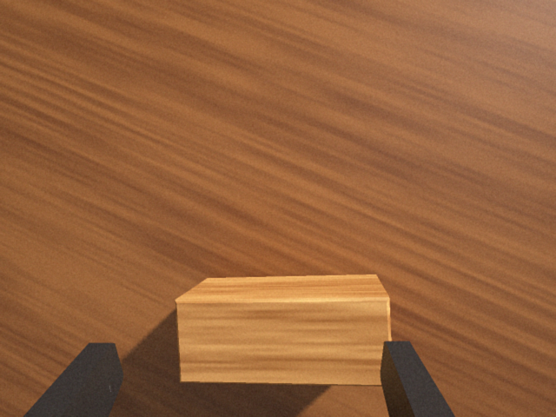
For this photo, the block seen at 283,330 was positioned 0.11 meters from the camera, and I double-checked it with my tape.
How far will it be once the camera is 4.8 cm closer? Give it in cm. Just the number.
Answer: 6.2
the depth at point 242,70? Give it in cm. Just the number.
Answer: 14.2
